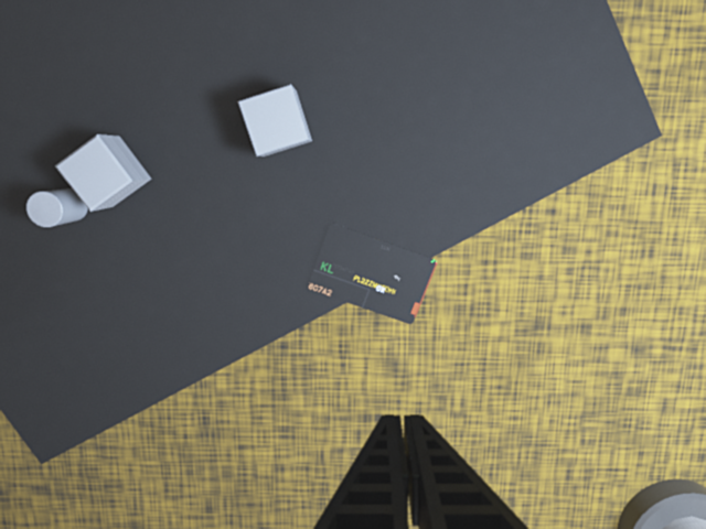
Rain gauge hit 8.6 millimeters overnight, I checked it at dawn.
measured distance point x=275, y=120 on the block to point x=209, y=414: 239 millimeters.
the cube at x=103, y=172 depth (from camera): 339 millimeters.
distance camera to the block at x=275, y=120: 333 millimeters.
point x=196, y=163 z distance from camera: 373 millimeters.
